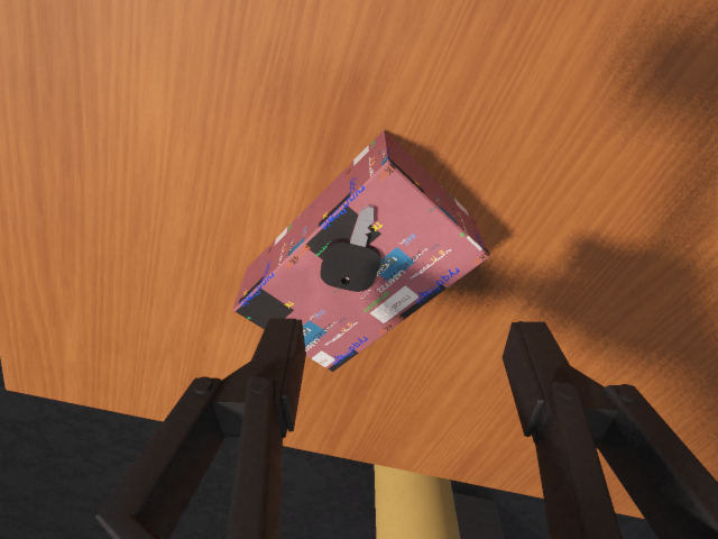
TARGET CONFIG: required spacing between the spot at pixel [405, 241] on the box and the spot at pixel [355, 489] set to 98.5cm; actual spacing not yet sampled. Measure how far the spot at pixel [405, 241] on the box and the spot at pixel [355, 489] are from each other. 161.6cm
